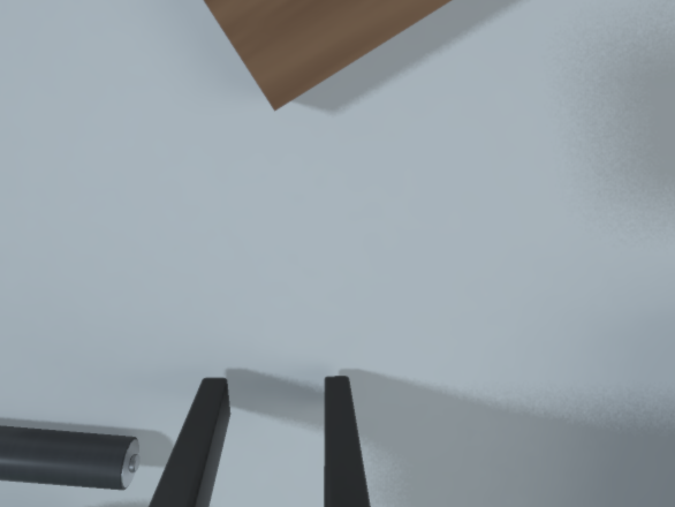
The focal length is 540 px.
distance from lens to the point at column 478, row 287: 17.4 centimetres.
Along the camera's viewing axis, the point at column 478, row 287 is 17.4 centimetres out.
